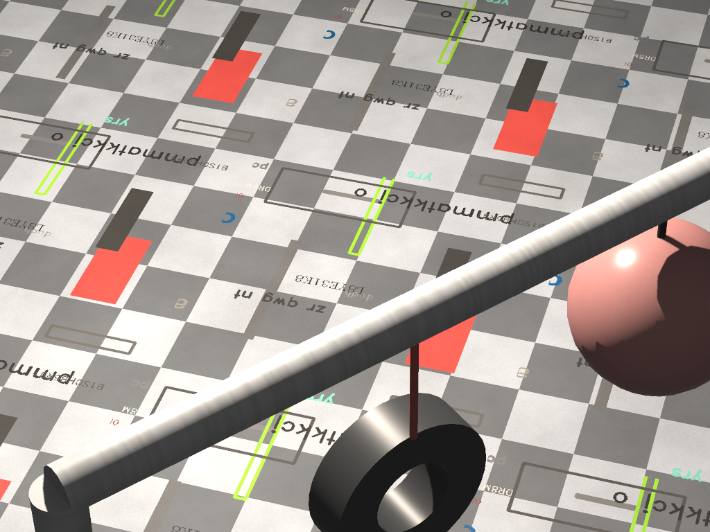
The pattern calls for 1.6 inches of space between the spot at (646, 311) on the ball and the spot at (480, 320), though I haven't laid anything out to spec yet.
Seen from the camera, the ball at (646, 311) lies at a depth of 27.8 inches.
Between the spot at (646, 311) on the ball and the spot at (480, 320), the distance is 11.5 inches.
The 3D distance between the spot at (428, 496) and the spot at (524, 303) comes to 11.2 inches.
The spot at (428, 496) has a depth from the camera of 28.8 inches.
